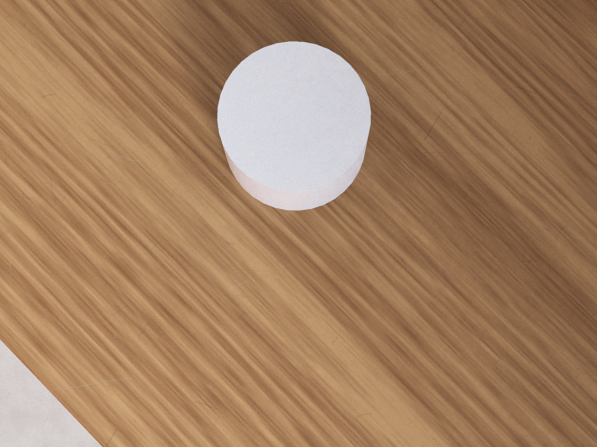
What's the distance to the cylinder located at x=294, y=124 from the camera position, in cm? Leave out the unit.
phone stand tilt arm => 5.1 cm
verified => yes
47.3
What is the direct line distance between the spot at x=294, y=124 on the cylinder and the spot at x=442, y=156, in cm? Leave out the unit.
7
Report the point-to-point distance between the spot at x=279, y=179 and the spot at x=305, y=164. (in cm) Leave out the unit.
1.1
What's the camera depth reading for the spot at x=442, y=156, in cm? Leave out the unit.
51.4
